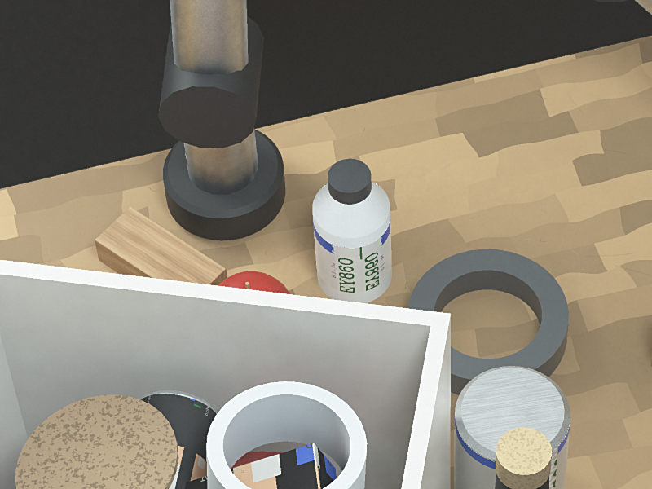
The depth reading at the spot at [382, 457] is 156cm.
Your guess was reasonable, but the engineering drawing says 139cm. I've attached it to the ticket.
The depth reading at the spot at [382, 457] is 139cm.
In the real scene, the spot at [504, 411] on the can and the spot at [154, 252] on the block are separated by 29cm, point to point.
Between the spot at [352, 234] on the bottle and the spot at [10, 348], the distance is 23cm.
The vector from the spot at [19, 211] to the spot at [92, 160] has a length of 89cm.
